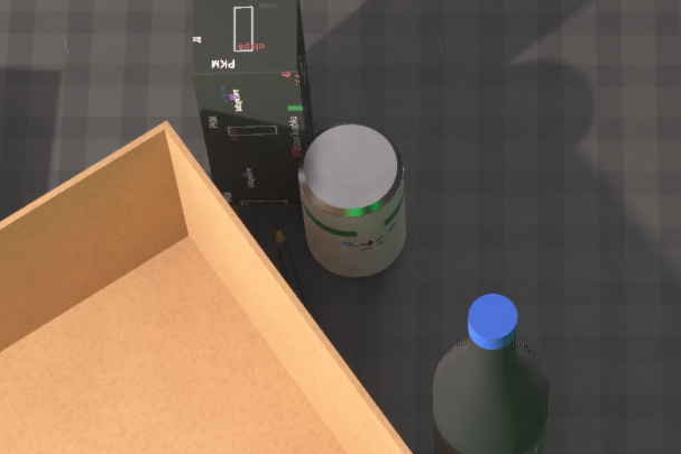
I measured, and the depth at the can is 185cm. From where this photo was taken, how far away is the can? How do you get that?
Depth ≈ 185.0 cm (given)
Answer: 185.0 cm
